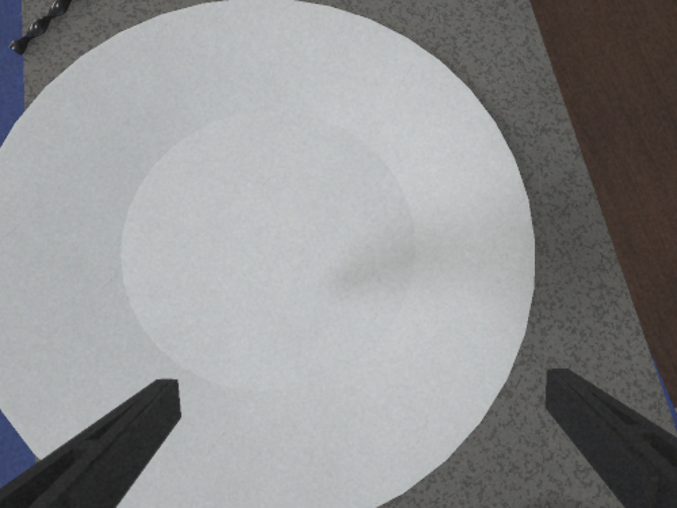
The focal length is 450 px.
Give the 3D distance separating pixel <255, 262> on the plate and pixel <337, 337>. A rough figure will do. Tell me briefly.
Roughly 5 centimeters.
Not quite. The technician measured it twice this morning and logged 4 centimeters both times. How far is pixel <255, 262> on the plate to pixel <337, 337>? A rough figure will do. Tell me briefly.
According to the information above, 4 centimeters.
